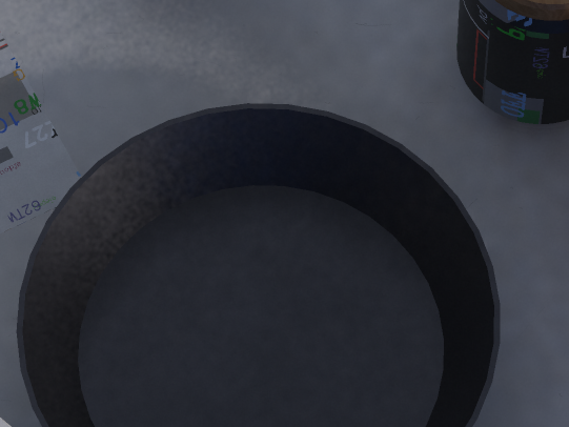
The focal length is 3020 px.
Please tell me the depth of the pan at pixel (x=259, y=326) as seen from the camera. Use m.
~1.54m
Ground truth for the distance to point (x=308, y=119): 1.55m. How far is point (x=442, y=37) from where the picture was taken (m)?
~1.62m
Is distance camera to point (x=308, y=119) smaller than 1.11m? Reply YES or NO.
NO
